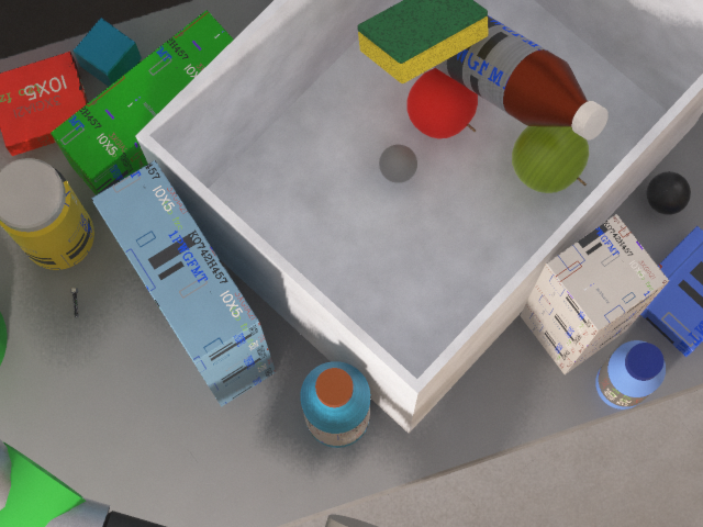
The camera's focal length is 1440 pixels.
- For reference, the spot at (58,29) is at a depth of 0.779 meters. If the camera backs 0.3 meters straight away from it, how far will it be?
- 1.079 meters
